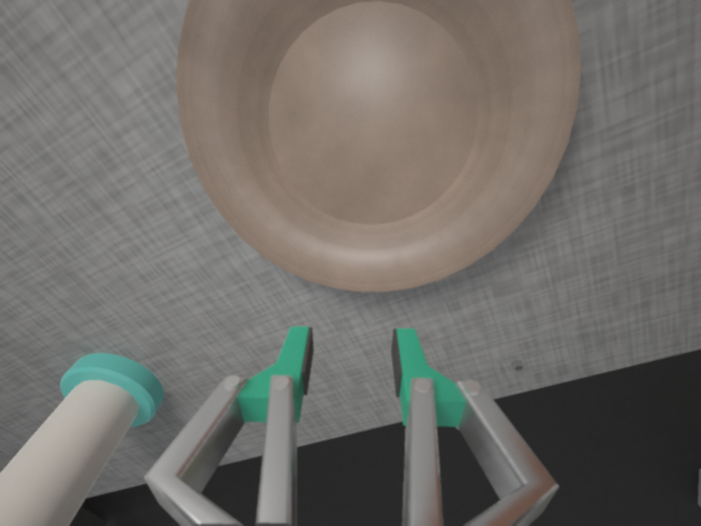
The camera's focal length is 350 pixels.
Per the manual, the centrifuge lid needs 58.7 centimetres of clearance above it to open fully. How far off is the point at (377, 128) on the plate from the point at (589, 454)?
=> approx. 181 centimetres
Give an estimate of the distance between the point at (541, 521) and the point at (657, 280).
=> approx. 212.7 centimetres
